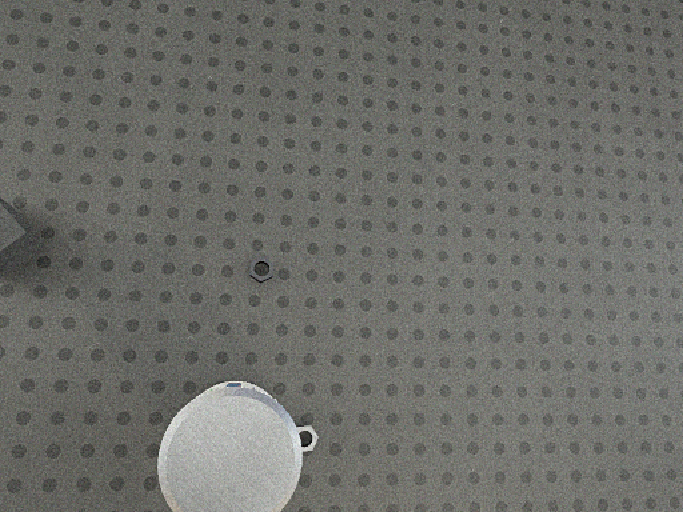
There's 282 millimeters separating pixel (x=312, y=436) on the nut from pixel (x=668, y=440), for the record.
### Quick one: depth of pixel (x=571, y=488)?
The depth is 406 millimeters.

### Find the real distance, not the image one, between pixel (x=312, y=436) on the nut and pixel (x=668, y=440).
I get 282 millimeters.

